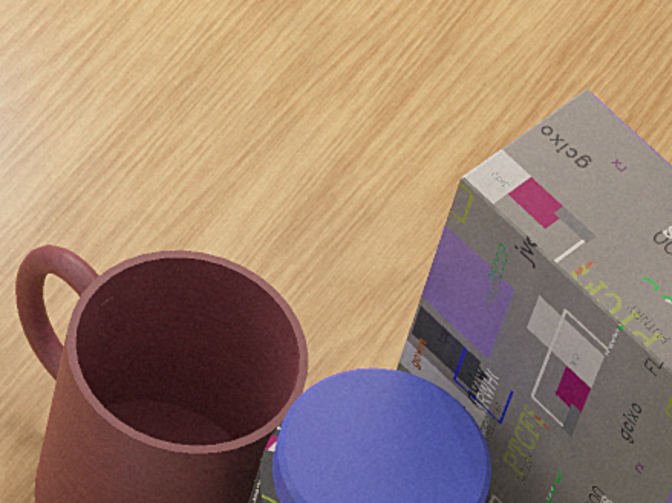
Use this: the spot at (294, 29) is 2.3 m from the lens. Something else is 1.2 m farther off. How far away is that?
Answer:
That would be 3.5 m.
